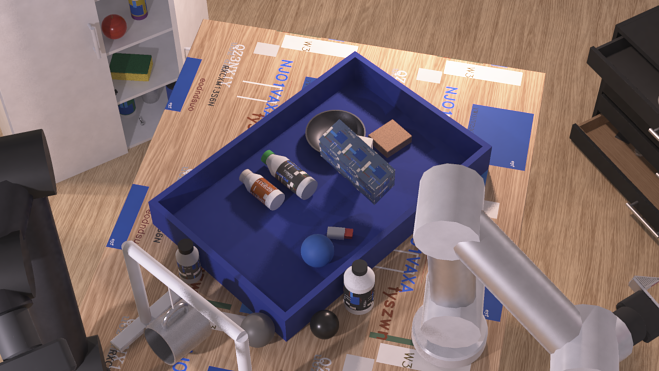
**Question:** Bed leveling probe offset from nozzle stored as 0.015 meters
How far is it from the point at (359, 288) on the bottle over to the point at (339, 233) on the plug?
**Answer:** 0.2 meters

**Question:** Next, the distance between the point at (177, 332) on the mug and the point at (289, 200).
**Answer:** 0.45 meters

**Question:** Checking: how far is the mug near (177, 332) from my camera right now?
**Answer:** 2.11 meters

